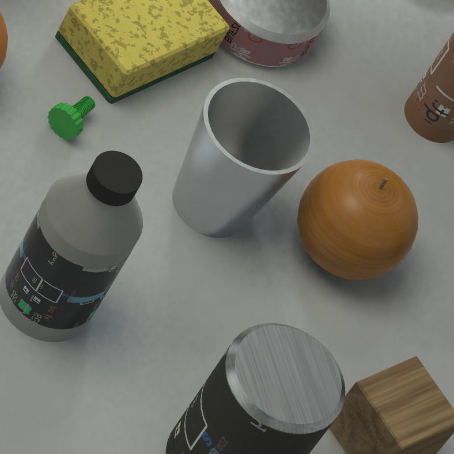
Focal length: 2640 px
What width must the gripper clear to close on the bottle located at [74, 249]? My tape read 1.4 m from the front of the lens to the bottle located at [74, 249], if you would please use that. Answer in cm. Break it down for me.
Distance ≈ 140.0 cm (given)
Edge pixels: (33, 220), (120, 269)
Apparent size = √((120 − 33)² + (269 − 220)²) = 100 px
True size = distance × apparent size ÷ focal length = 140.0 × 100 ÷ 2640 = 5.3 cm
